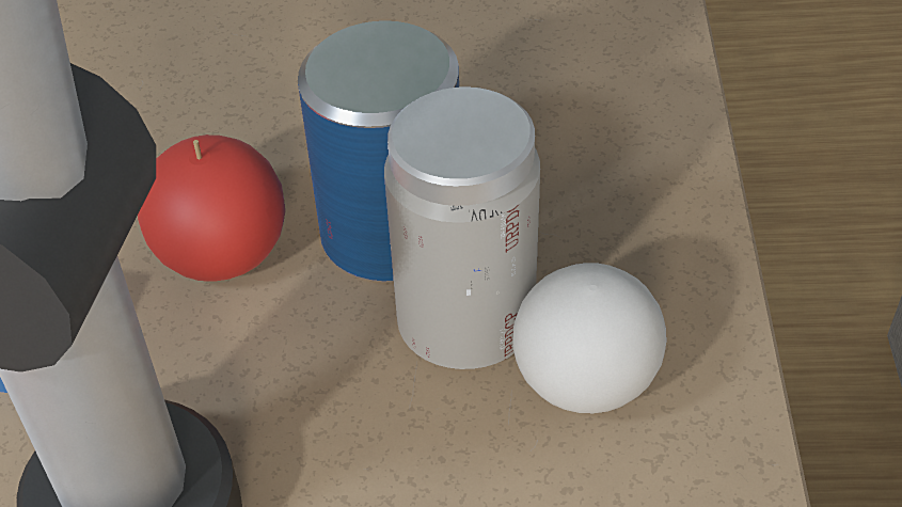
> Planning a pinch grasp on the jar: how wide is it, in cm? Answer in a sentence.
Measured across, the jar comes to 6.3 cm.
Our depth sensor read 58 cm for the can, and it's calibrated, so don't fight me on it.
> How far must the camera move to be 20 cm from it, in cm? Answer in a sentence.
It works out to 38 cm.
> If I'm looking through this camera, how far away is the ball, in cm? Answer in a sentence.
Measured from the camera, the ball is 55 cm away.
